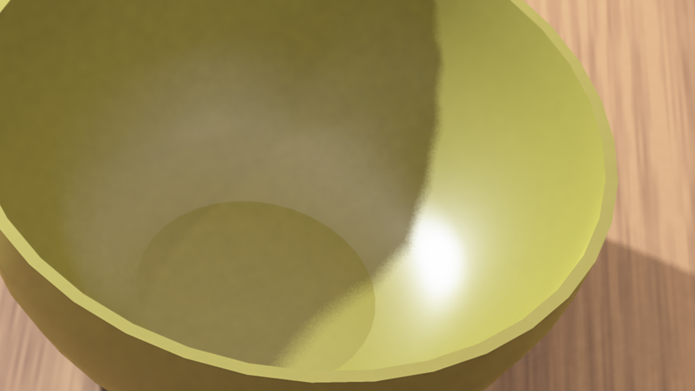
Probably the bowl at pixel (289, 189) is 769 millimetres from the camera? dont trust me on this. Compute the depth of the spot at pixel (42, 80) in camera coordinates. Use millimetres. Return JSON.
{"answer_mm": 527}

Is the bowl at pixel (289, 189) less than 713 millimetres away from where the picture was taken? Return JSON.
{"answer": true}

